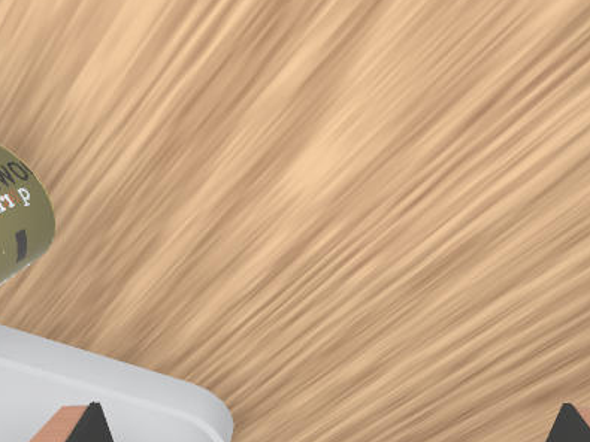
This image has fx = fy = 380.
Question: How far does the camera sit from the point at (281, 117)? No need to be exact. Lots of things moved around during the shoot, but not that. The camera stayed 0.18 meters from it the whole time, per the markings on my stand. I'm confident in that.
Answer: 0.18 meters.

